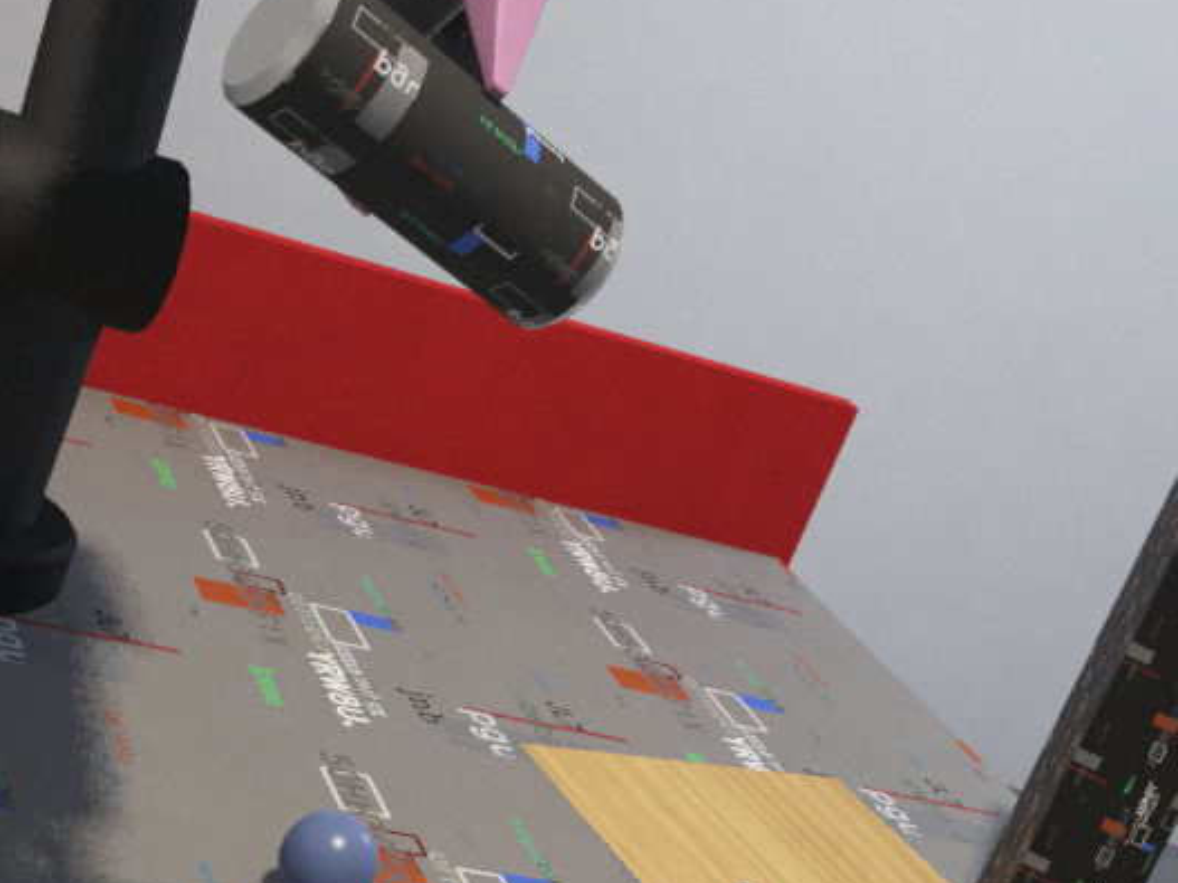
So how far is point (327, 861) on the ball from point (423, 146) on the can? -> 14.6 in
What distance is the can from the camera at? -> 26.3 in
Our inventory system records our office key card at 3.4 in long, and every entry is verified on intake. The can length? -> 5.5 in
